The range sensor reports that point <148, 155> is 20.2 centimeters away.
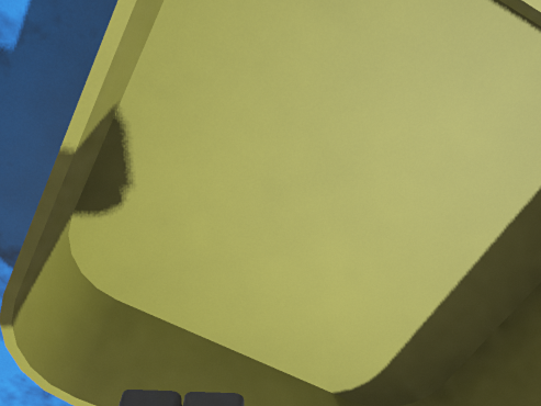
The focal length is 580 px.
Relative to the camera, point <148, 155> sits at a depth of 20.2 centimeters.
